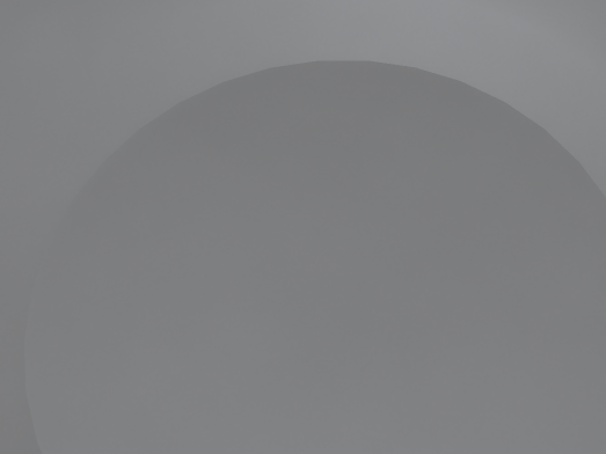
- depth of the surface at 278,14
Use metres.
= 0.295
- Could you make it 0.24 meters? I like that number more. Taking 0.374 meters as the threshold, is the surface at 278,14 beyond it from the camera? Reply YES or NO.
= NO.
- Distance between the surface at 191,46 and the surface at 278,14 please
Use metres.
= 0.023
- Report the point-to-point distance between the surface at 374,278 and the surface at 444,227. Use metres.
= 0.02
